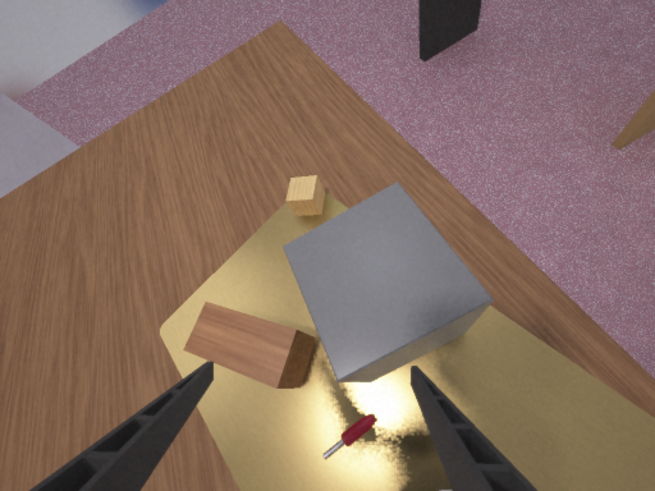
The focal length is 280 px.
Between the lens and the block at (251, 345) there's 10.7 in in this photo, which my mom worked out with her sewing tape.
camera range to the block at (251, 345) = 10.7 in
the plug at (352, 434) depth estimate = 10 in
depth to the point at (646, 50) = 60.1 in
